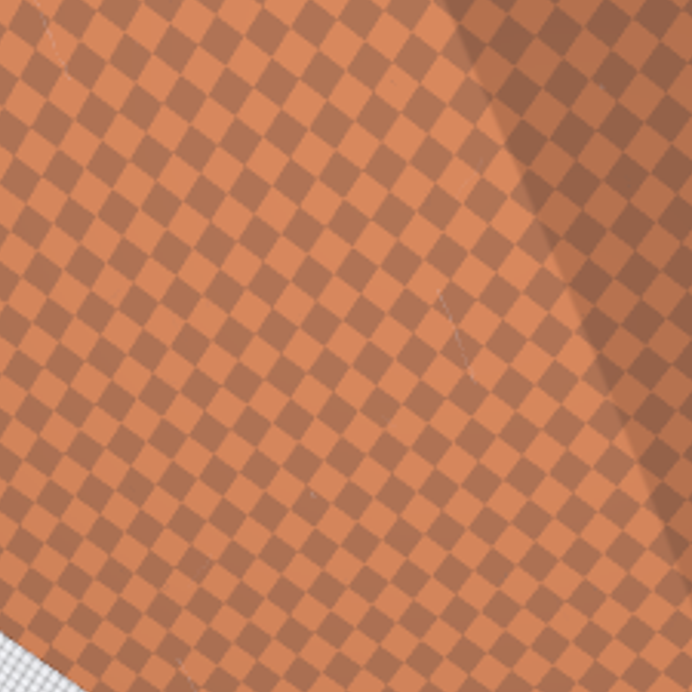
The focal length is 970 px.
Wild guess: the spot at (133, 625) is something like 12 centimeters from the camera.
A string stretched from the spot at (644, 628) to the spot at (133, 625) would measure 22 centimeters.
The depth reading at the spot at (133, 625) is 43 centimeters.
